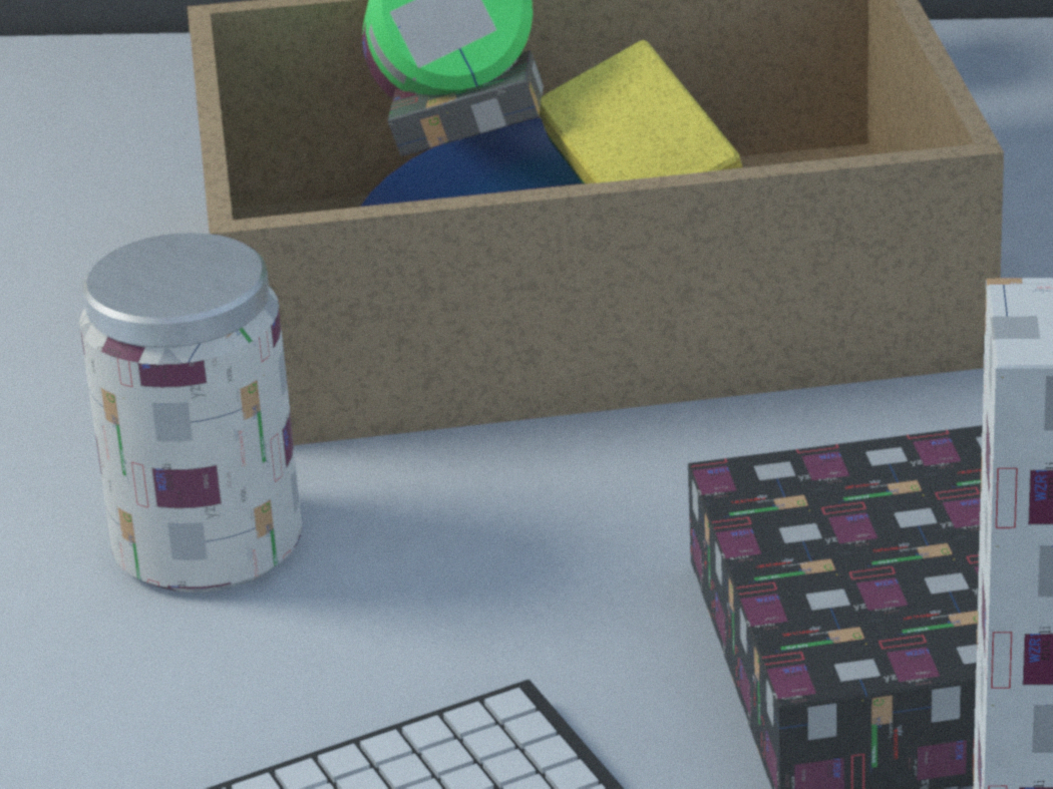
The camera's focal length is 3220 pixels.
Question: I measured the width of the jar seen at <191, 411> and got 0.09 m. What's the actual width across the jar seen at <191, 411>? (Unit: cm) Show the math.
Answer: Actual span = 9.0 cm (as stated)
There's nothing to calculate: the width is 9.0 cm.
